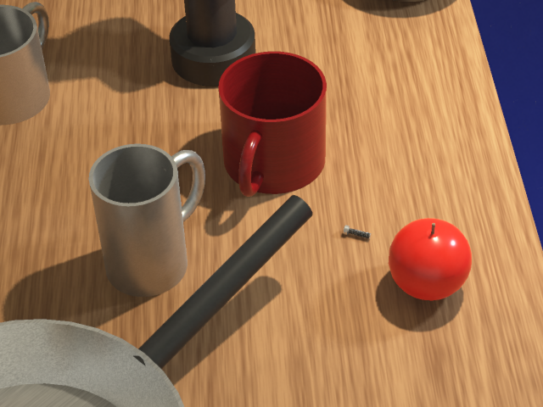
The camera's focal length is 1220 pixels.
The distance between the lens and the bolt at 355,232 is 38.7 inches.
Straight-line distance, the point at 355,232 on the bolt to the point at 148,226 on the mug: 7.2 inches.
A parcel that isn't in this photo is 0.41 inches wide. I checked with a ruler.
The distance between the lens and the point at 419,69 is 44.5 inches.
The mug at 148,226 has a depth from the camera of 35.2 inches.
